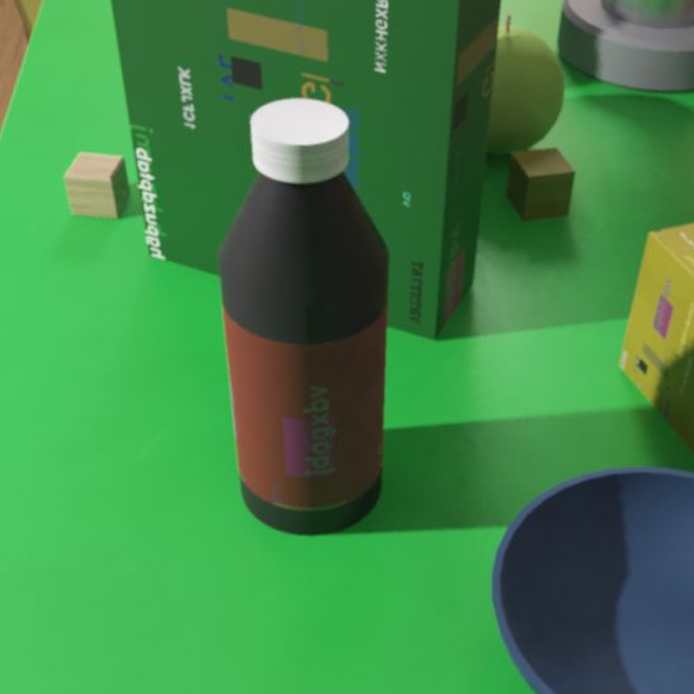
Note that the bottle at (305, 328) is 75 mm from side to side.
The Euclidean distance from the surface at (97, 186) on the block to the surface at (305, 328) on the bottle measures 365 mm.
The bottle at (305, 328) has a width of 75 mm.
